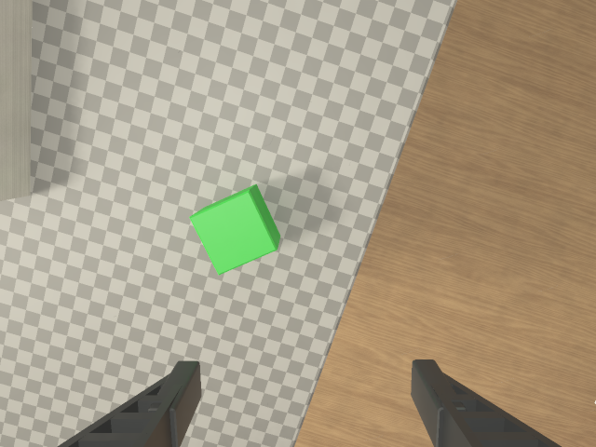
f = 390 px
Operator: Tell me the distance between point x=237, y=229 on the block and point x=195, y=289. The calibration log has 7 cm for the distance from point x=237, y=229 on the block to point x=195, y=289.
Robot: 7 cm, as you mentioned.
